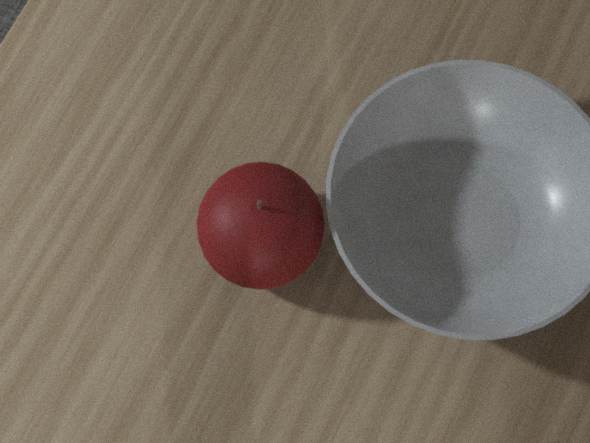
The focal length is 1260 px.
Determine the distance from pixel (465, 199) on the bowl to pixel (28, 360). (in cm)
29.5 centimetres

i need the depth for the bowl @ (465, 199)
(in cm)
81 centimetres

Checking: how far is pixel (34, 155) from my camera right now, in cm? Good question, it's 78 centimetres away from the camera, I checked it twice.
78 centimetres

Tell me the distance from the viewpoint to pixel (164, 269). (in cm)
75.8 centimetres

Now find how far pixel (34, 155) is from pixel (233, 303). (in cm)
15.7 centimetres

